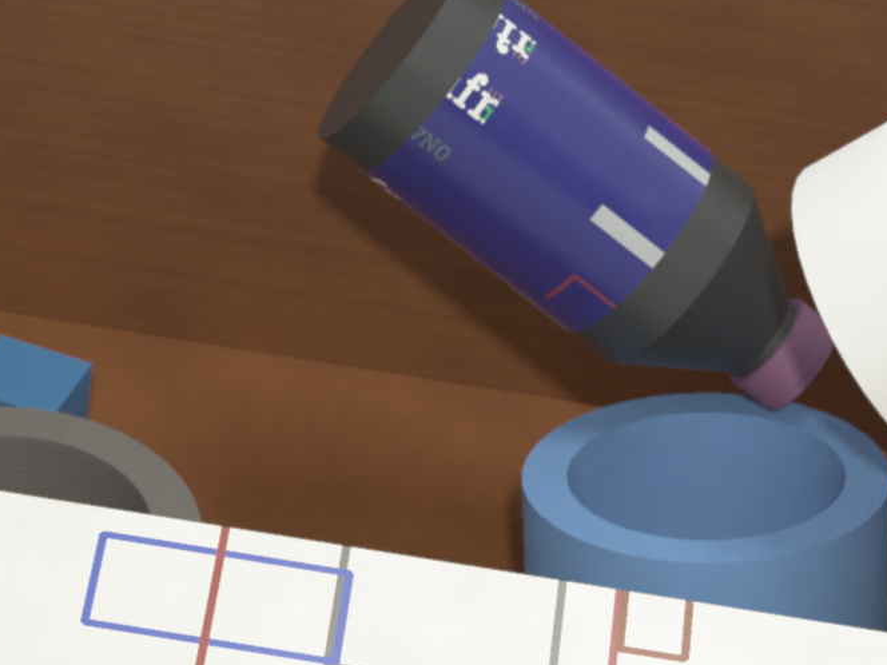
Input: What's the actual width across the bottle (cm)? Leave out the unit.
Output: 6.3
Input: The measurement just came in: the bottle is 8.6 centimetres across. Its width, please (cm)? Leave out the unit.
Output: 8.6
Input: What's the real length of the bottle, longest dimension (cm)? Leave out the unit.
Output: 21.2
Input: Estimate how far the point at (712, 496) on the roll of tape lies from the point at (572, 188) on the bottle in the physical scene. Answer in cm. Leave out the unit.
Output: 15.8
